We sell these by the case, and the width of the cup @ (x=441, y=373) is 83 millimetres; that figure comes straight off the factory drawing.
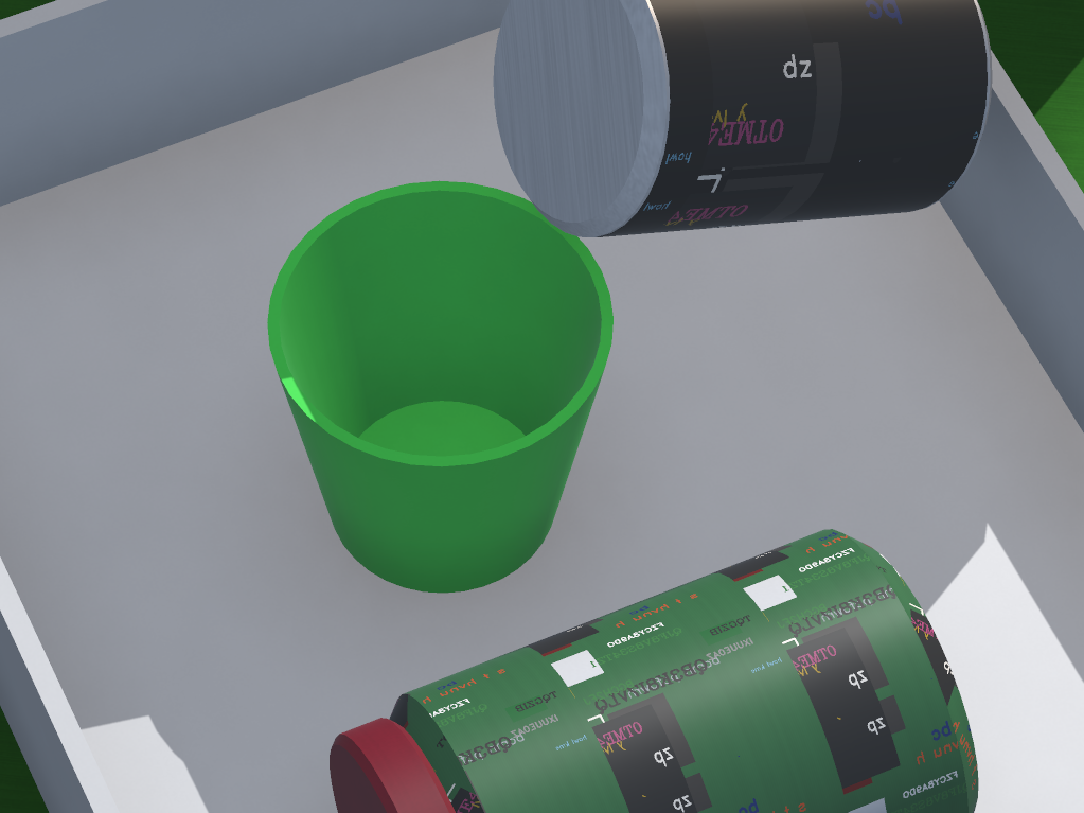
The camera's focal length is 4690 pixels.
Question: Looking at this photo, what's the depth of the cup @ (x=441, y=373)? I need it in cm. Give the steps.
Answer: Actual size = 8.3 cm (your figure)
Edges: (268, 327), (583, 432)
Size in pixels = √((583 − 268)² + (432 − 327)²) = 332 px
Distance = focal length × actual size ÷ size in pixels = 4690 × 8.3 ÷ 332 = 117.2 cm
